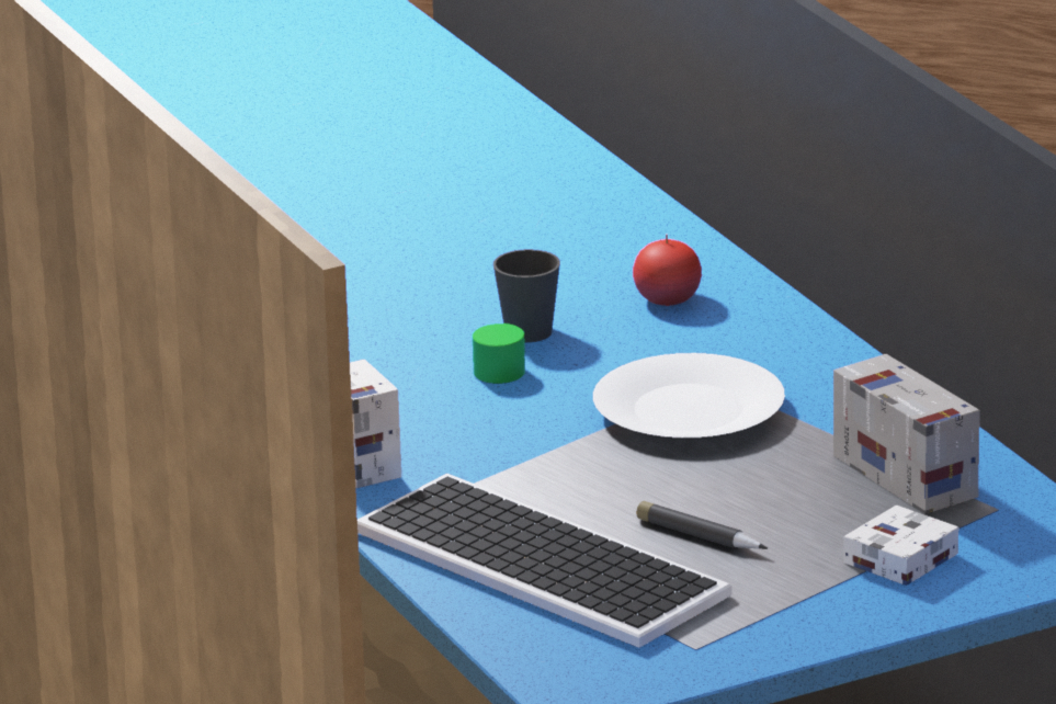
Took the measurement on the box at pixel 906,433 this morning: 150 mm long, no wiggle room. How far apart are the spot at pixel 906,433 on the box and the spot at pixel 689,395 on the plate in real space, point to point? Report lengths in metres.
Straight line: 0.28 m.
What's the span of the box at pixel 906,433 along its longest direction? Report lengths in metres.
It's 0.15 m long.
